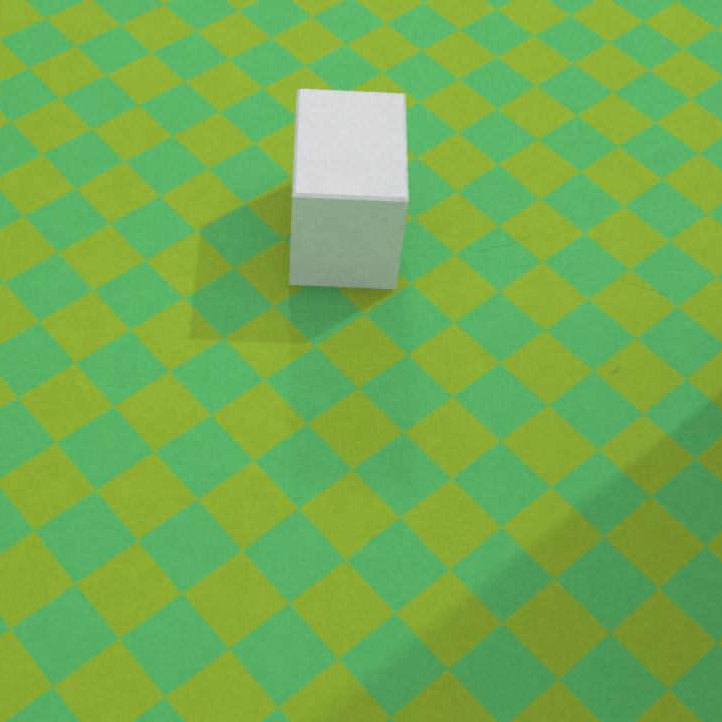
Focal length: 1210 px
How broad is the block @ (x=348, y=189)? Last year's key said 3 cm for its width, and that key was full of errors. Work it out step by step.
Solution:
Distance ≈ 34.1 cm
Endpoints: (292, 186), (407, 191)
Size in pixels = √((407 − 292)² + (191 − 186)²) = 115 px
Physical size = distance × size in pixels / focal length = 34.1 × 115 / 1210 = 3.2 cm
